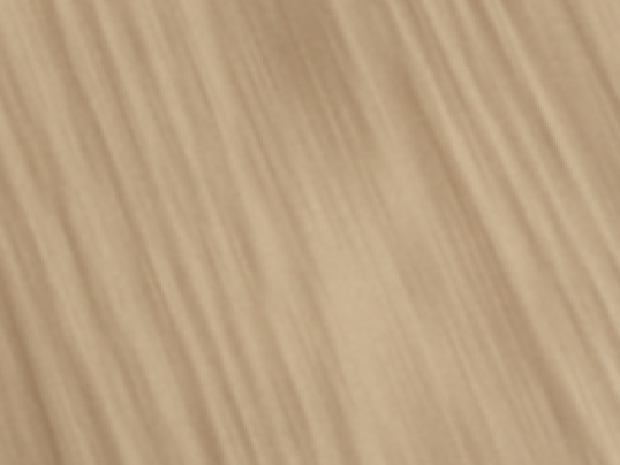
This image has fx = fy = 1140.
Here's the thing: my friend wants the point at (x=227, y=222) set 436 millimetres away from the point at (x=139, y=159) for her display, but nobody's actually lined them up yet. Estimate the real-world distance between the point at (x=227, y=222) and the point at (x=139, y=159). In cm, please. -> Roughly 1.7 cm in a straight line.
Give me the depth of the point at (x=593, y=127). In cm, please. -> I'd estimate 17.9 cm.
